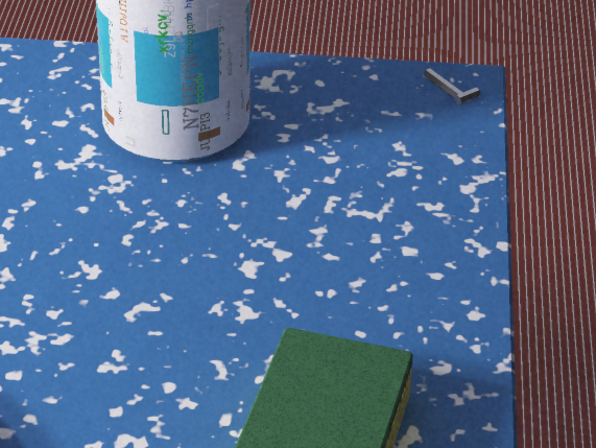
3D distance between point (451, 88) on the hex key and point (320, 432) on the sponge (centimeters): 31.9
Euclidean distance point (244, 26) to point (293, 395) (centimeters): 24.2
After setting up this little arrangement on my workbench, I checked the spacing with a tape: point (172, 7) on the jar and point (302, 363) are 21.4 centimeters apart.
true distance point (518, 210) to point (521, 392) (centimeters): 34.5
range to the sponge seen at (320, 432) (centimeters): 78
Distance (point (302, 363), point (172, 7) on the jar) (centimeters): 21.4
